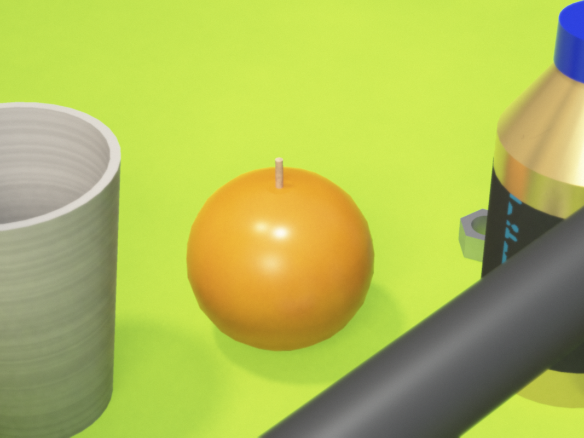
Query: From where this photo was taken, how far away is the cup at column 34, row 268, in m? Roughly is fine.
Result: ~0.34 m.
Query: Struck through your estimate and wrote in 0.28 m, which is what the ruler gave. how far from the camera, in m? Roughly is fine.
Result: 0.28 m.
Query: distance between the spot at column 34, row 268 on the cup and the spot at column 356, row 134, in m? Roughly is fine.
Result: ~0.19 m.
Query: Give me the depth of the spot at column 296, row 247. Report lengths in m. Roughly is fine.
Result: ~0.32 m.
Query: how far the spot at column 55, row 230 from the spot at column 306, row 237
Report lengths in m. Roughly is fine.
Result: ~0.07 m.
